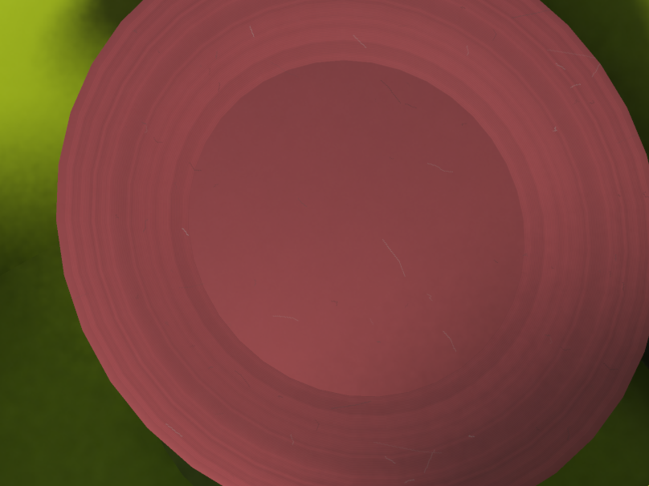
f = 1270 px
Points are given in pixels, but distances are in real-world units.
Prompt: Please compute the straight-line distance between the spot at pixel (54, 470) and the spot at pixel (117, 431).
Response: approx 3.6 cm

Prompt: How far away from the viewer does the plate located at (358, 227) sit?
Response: It's about 49.3 cm away.

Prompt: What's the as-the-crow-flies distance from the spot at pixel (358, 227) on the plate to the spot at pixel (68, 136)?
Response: The distance is about 11.6 cm.

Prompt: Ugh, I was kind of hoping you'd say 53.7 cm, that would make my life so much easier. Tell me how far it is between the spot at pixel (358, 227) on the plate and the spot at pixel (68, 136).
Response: The distance is about 11.6 cm.

